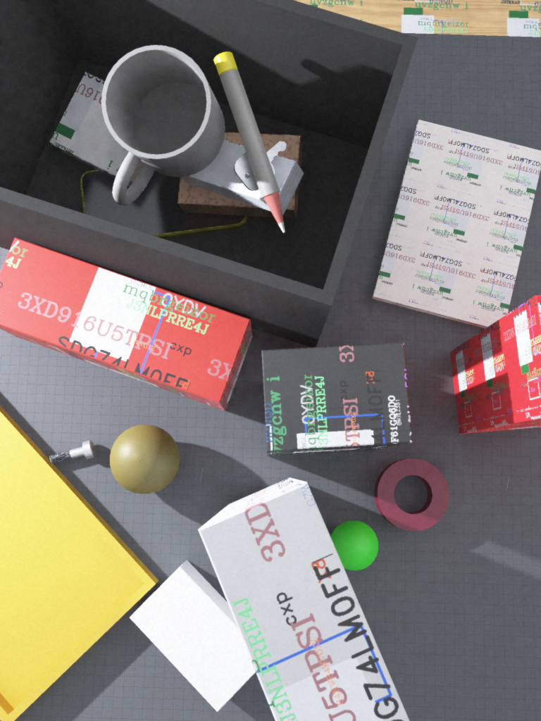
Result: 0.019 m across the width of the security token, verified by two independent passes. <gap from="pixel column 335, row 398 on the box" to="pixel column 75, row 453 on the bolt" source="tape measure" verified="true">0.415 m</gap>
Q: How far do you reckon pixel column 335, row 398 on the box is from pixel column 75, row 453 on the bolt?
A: 0.415 m.
